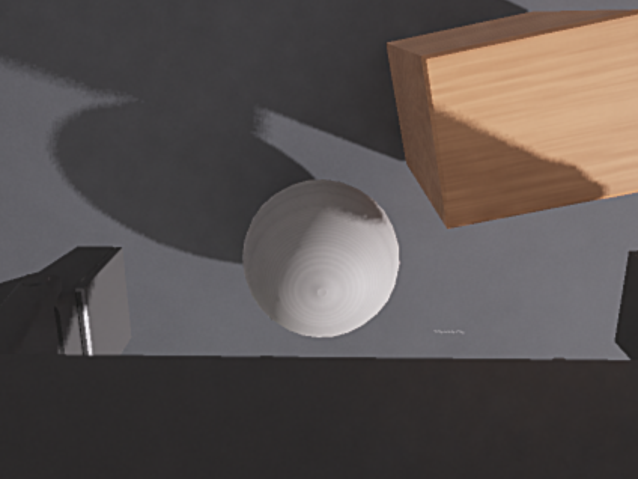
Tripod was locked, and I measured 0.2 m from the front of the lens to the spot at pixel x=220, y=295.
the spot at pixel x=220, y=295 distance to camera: 0.2 m
